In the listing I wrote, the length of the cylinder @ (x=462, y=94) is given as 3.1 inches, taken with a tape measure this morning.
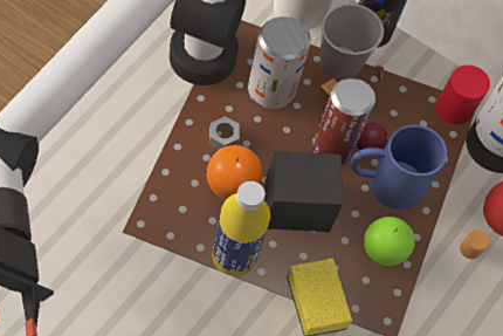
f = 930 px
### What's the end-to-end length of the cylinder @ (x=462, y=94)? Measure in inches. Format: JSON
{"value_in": 3.1}

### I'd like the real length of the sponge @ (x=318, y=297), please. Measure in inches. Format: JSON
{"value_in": 3.6}

